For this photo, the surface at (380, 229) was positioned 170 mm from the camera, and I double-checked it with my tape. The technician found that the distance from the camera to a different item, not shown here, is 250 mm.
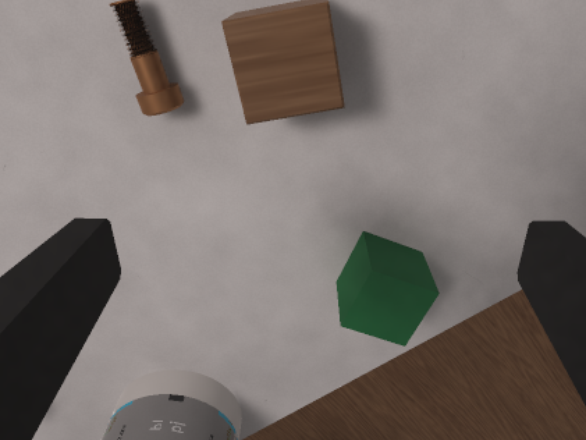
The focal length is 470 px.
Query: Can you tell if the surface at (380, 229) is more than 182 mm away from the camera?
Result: no
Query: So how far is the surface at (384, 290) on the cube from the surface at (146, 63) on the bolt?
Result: roughly 101 mm
